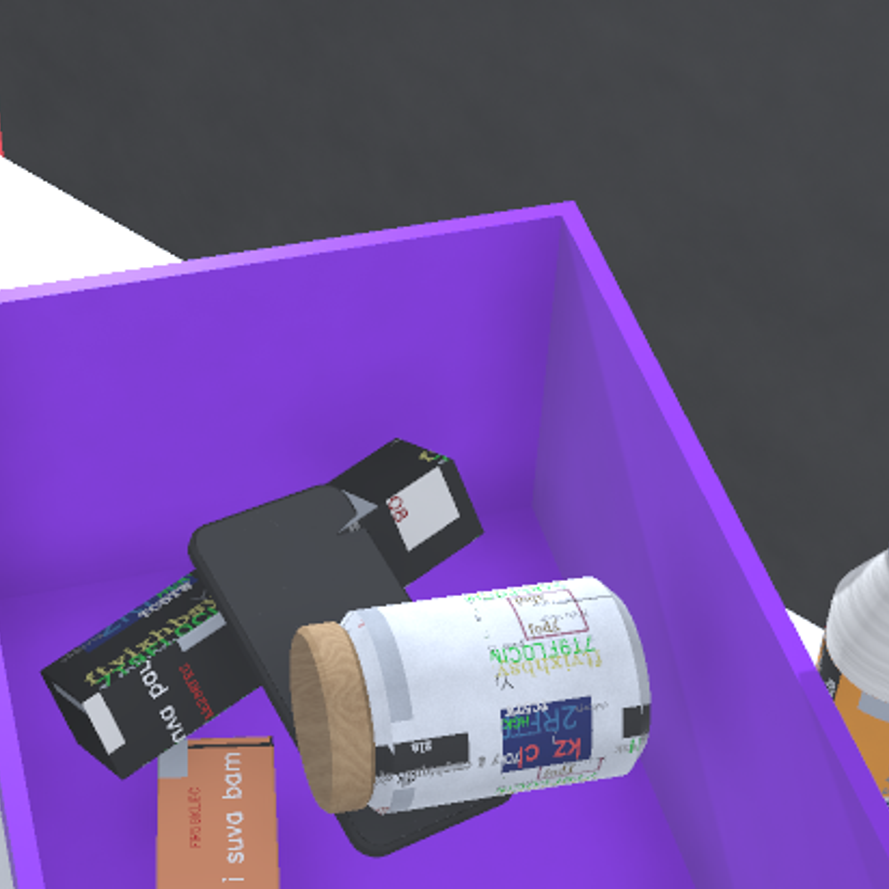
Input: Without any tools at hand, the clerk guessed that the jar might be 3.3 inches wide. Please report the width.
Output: Edge to edge, the jar spans 2.7 inches.
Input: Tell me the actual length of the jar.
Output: Along its longest axis, the jar measures 4.9 inches.
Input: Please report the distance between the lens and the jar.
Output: The range from the camera to the jar is 29.6 inches.
